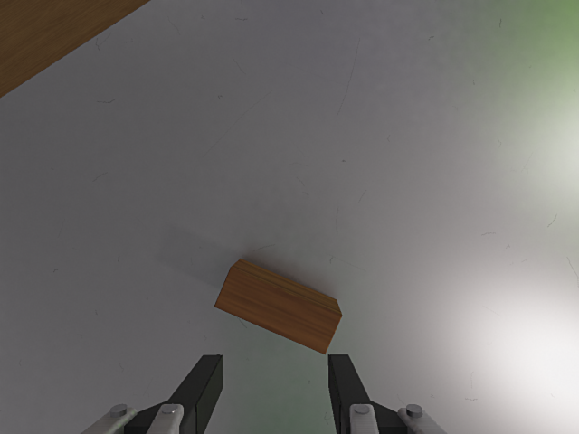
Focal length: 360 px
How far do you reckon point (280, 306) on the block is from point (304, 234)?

Roughly 2.7 inches.

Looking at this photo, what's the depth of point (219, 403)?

Roughly 12.3 inches.

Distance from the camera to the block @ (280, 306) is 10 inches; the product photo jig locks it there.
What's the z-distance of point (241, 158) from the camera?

Roughly 11.6 inches.

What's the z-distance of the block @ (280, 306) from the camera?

10 inches.

